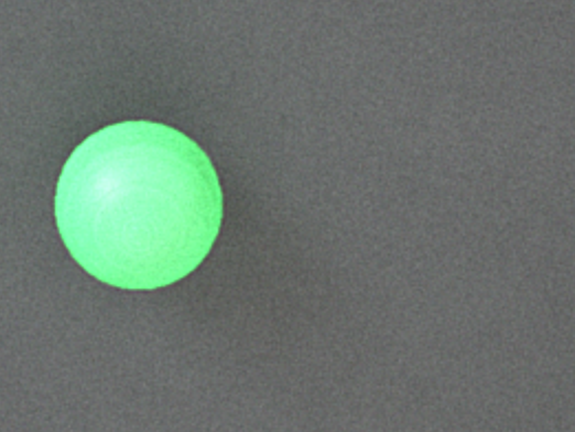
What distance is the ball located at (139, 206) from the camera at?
About 22.3 cm from the camera.

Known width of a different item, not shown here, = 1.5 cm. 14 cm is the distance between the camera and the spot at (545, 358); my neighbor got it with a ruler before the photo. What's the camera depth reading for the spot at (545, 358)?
You said it's 14 cm.

